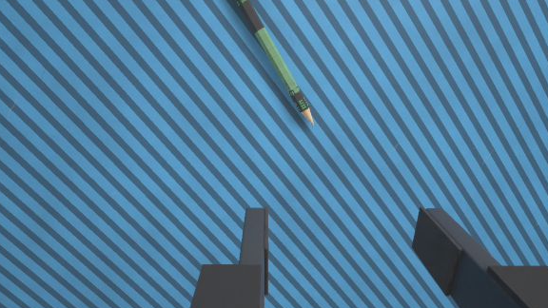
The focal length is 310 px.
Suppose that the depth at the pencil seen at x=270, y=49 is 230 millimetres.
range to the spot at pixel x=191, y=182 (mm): 252
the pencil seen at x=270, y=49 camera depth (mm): 230
